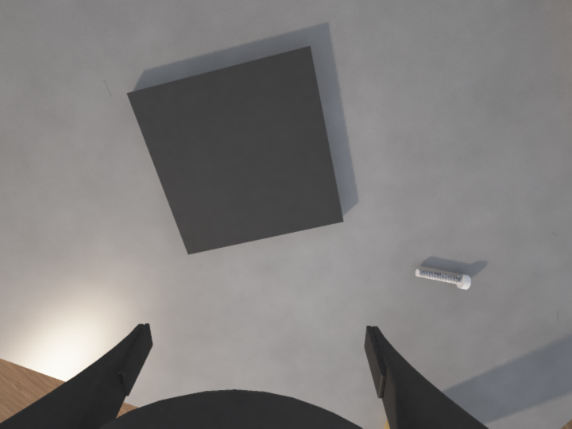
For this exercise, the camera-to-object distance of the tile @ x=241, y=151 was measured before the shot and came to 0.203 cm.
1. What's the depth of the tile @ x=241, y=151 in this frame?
About 0.203 m, going by the photo. Is 0.203 cm a typo?
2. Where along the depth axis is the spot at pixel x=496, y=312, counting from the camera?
0.253 m.
